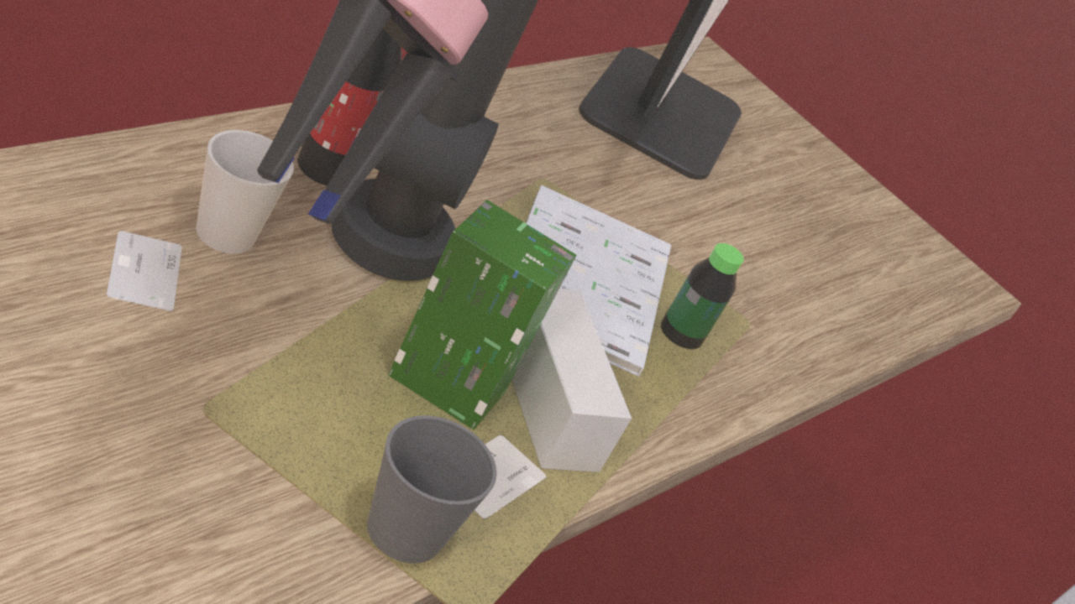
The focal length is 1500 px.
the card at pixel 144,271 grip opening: 0.05 metres.
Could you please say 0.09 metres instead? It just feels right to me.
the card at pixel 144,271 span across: 0.05 metres.
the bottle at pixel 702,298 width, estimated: 0.04 metres.
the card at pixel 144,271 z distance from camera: 1.25 metres.
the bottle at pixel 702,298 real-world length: 0.11 metres.
